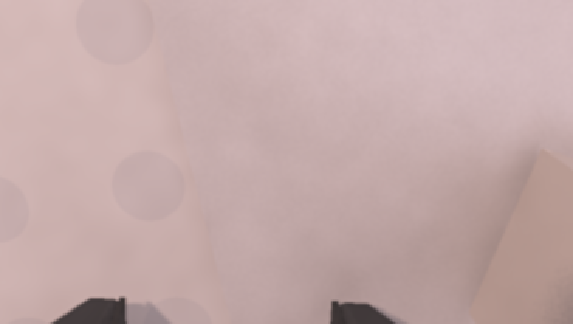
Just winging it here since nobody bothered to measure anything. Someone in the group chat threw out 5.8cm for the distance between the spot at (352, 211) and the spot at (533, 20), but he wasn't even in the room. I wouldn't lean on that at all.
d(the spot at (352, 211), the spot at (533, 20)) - 4.4cm
